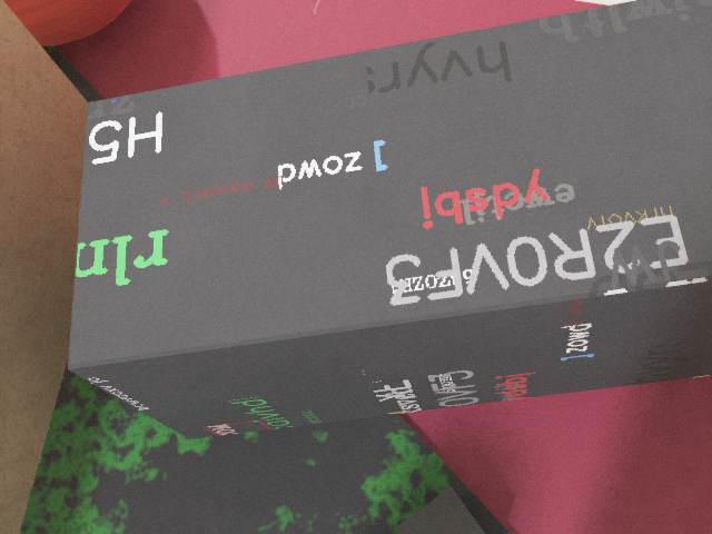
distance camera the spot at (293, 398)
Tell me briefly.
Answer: I'd estimate 8.4 inches.
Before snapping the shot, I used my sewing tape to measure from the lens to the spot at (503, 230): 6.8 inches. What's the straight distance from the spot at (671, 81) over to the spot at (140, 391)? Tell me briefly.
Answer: 5.5 inches
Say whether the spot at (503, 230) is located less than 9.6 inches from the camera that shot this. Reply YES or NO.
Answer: YES
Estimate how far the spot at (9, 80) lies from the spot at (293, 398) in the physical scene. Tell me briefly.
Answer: It comes to 4.6 inches.
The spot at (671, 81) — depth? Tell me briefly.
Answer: It's 7.1 inches away.
